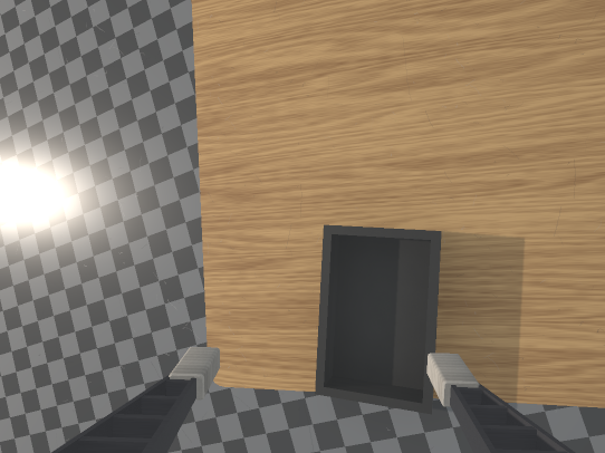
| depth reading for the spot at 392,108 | 298 mm. |
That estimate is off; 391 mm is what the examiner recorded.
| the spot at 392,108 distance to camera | 391 mm. |
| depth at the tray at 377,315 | 391 mm. |
